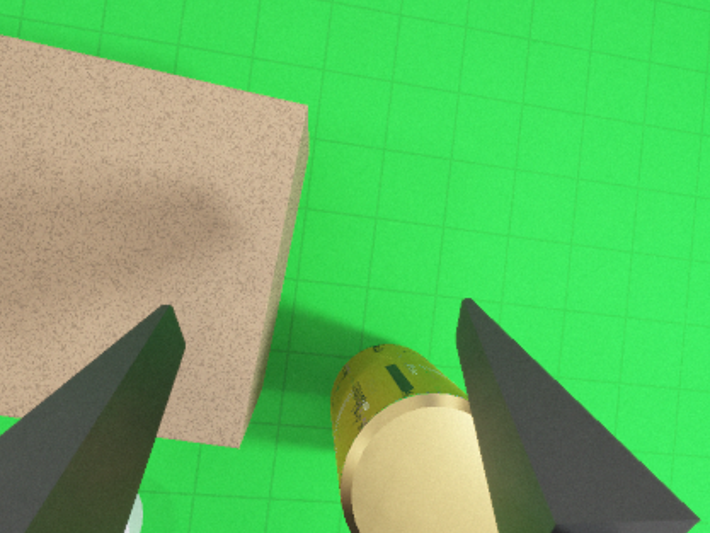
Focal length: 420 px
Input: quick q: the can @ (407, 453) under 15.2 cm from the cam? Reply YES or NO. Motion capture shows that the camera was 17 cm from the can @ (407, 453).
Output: NO.
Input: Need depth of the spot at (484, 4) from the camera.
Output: Roughly 28.2 cm.
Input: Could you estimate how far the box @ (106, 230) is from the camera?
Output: Roughly 18 cm.
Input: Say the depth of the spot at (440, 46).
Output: Roughly 27.9 cm.
